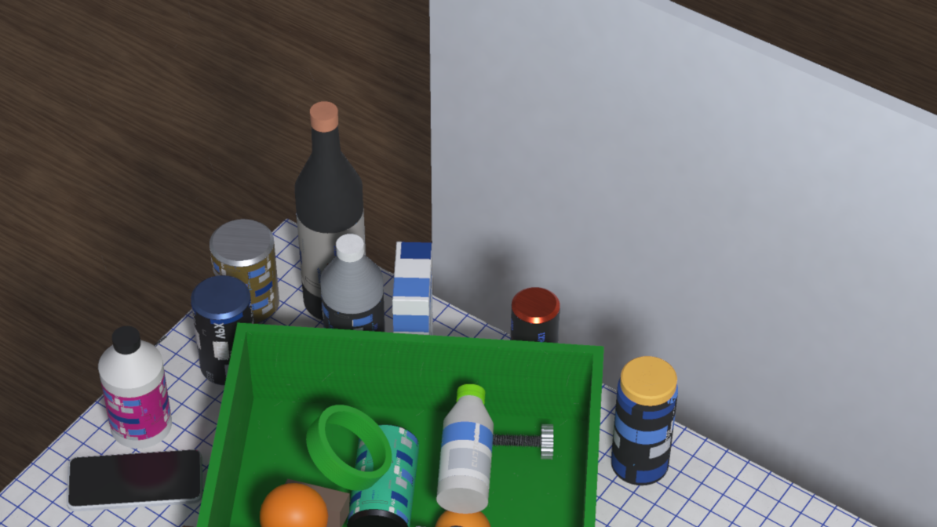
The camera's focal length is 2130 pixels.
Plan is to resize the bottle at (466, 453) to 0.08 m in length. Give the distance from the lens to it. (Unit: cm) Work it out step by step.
Physical span ≈ 14.2 cm
Edges: (461, 513), (472, 384)
Span in pixels = √((472 - 461)² + (513 - 384)²) = 129 px
Distance = focal length · physical span / span in pixels = 2130 · 14.2 / 129 = 234.5 cm
